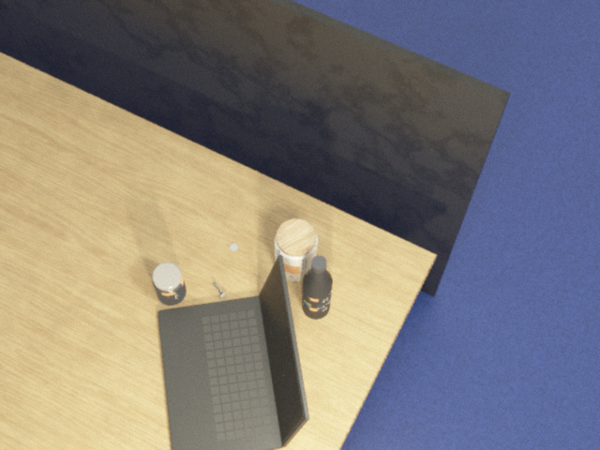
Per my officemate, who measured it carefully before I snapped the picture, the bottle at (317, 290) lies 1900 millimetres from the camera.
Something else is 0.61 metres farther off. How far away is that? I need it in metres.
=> 2.51 metres
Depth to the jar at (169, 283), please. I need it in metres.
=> 1.96 metres
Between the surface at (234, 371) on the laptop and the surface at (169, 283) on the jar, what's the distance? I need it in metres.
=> 0.23 metres
